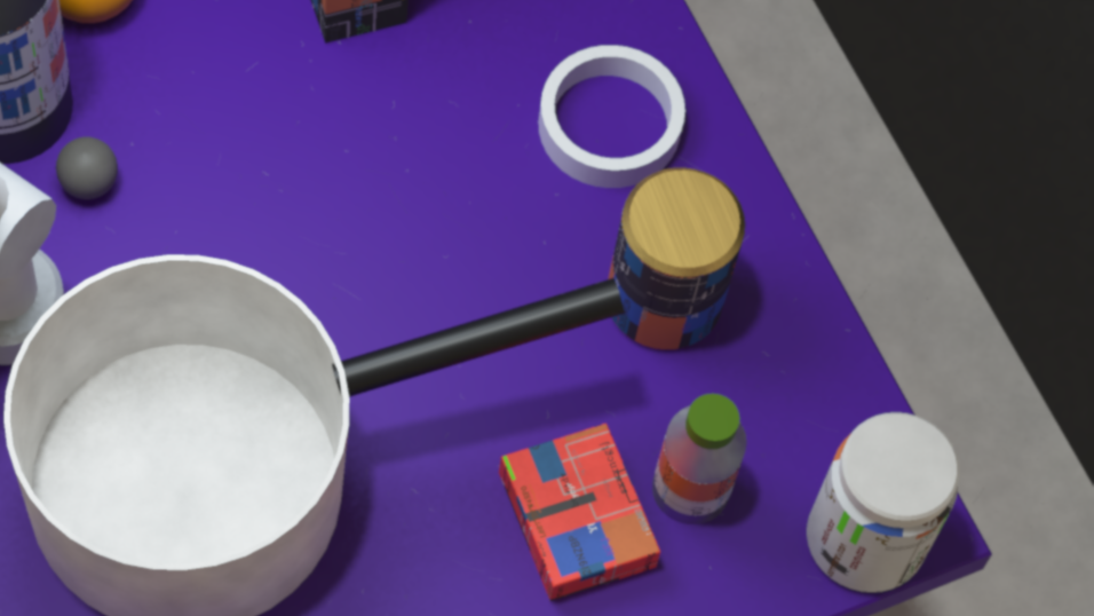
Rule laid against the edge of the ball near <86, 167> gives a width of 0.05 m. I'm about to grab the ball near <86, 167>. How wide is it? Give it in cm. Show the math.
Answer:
Actual size ~ 5.0 cm (your figure)
There's nothing to calculate: the width is 5.0 cm.
